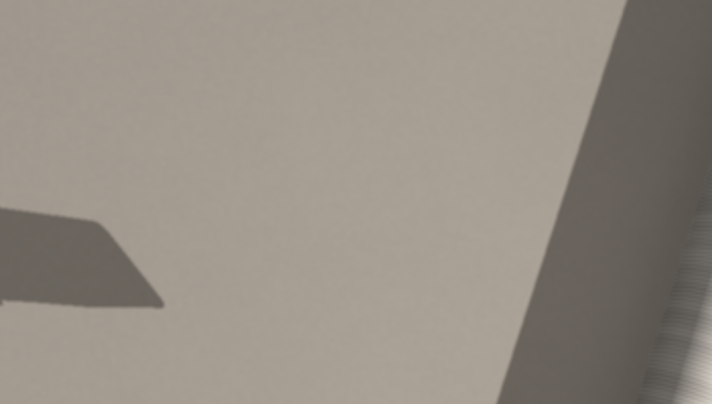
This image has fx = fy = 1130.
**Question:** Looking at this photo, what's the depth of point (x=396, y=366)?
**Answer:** approximately 10.4 centimeters

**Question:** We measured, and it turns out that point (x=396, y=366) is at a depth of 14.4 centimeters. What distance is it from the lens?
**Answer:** 14.4 centimeters

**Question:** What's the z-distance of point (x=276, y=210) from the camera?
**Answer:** approximately 14.8 centimeters

